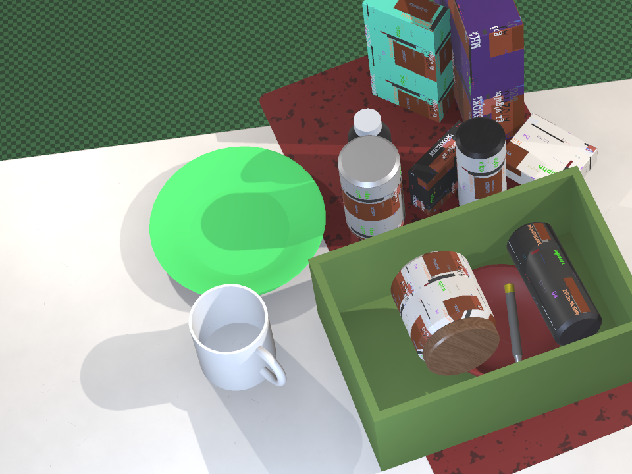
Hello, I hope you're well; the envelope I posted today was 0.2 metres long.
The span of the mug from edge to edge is 0.08 metres.
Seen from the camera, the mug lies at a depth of 2.29 metres.
